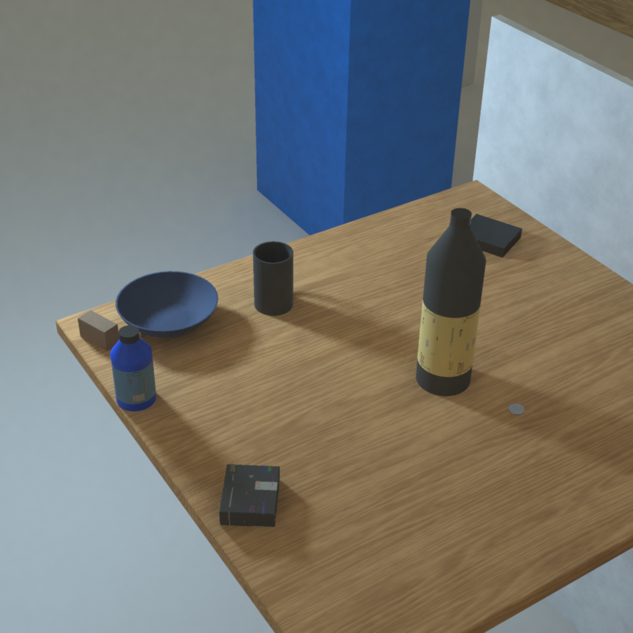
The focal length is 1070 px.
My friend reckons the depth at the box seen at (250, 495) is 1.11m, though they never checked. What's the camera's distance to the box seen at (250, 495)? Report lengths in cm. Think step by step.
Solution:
True size: about 7.6 cm
Opposite edges: (222, 494), (277, 496)
Size in the image = sqrt((277 - 222)^2 + (496 - 494)^2) = 55 px
Distance from the camera = focal length * true size / size in the image = 1070 * 7.6 / 55 = 147.9 cm
